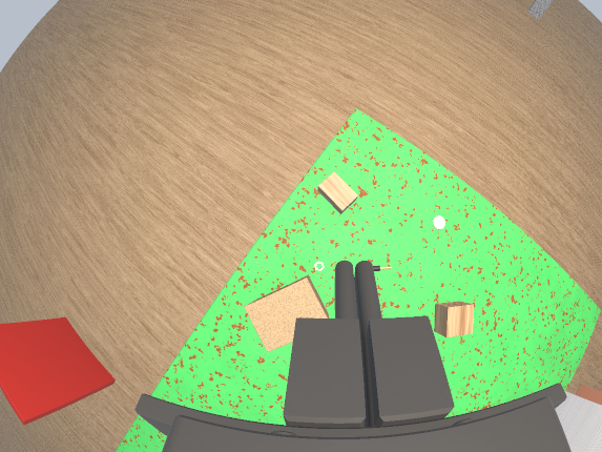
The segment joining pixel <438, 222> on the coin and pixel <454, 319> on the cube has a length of 15.4 cm.
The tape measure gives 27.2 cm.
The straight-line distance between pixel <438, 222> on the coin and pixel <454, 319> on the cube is 27.2 cm.
